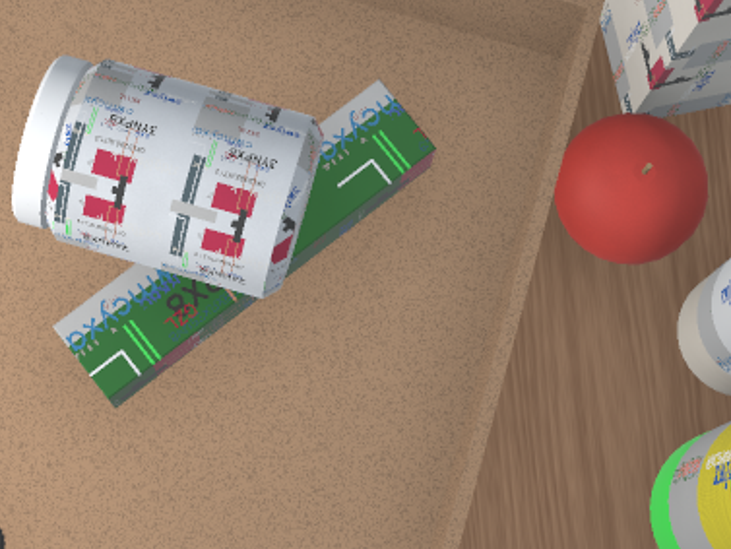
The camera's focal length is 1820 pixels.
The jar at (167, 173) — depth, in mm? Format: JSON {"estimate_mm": 737}
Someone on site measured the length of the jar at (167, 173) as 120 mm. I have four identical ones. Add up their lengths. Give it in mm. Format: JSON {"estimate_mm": 480}
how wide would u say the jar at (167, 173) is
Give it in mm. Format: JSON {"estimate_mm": 79}
